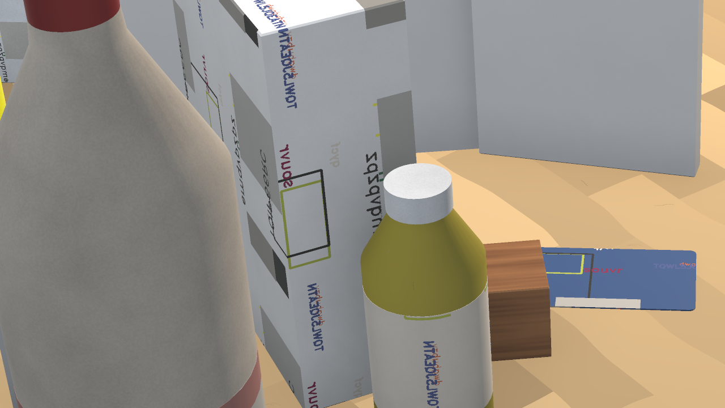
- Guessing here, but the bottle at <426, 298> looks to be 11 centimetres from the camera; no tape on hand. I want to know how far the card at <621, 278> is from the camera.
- 95.5 centimetres or so.
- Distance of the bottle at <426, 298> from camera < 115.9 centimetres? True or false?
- True
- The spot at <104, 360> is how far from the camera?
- 61 centimetres, roughly.
